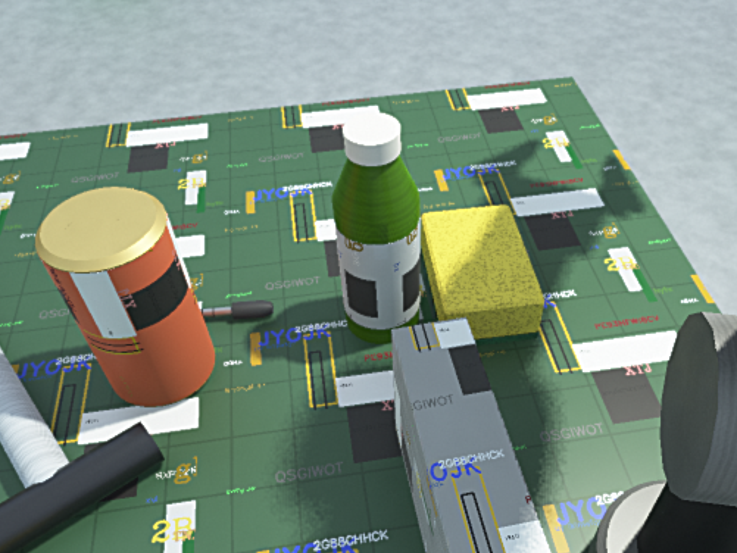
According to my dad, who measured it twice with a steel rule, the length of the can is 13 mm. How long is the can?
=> That 13 mm doesn't fit this picture. I'd estimate 13 centimetres.
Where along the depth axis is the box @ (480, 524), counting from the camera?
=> 28.1 centimetres
